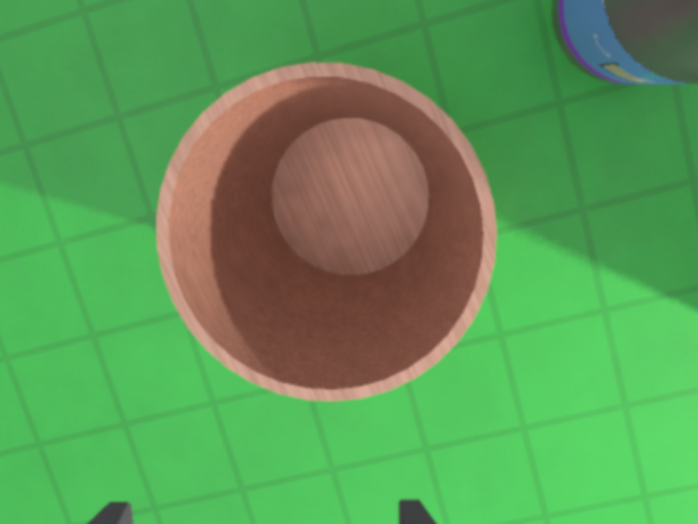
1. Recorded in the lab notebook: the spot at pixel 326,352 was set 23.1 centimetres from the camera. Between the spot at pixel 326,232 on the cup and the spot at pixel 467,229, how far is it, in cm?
I get 7.4 cm.
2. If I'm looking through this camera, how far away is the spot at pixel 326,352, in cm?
23.1 cm, as you mentioned.
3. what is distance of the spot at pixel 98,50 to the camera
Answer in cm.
That's 28 cm.
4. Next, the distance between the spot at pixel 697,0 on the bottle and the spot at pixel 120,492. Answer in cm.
It comes to 25.1 cm.
